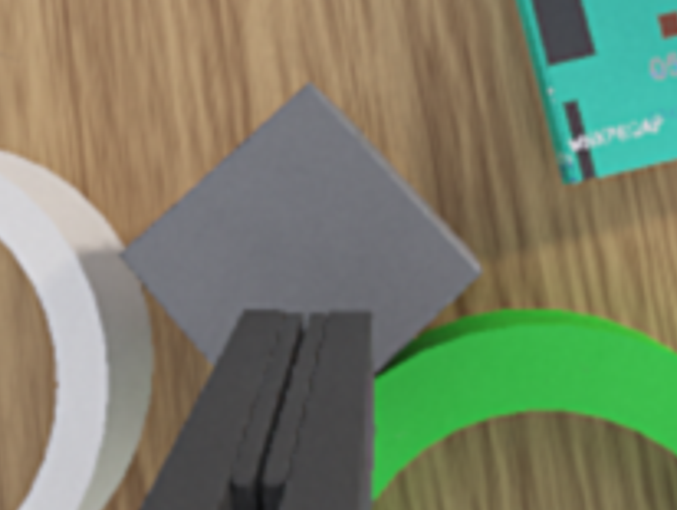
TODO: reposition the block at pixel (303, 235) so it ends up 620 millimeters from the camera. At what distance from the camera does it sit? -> 139 millimeters
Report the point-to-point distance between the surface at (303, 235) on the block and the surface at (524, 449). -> 73 millimeters
